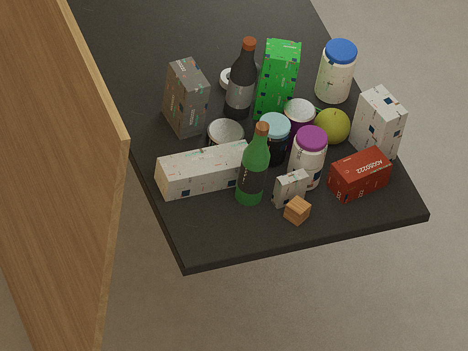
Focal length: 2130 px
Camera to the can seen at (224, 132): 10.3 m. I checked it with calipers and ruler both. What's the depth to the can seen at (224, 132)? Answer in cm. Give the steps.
Depth = 1030.0 cm (given)
There's nothing to calculate: the depth is 1030.0 cm.
